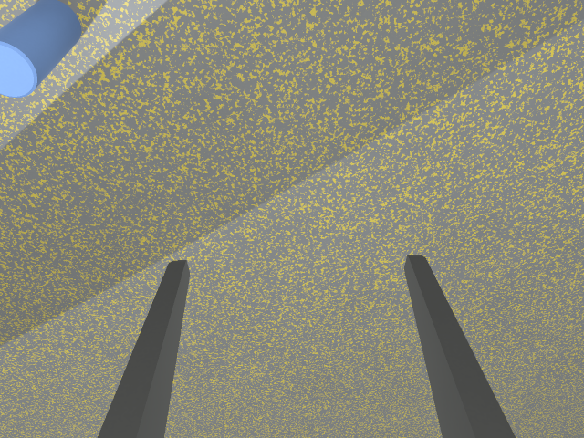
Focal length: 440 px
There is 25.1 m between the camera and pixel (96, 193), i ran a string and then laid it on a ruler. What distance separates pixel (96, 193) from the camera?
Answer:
25.1 m can't be right. It looks like about 25.1cm.
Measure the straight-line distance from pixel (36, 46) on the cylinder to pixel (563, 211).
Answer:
30cm.
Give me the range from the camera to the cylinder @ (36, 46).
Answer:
15.5cm.
